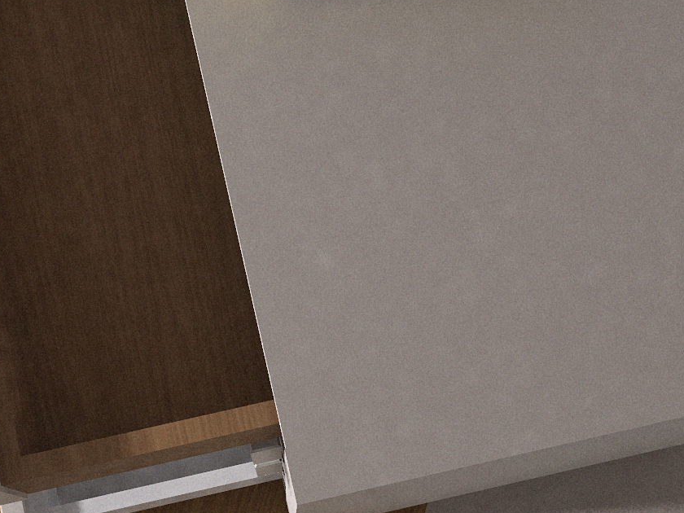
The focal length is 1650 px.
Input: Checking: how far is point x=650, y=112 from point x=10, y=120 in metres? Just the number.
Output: 0.239
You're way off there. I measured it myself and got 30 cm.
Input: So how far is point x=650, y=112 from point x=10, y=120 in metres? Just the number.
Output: 0.3
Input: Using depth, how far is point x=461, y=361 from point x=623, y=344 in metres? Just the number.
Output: 0.065
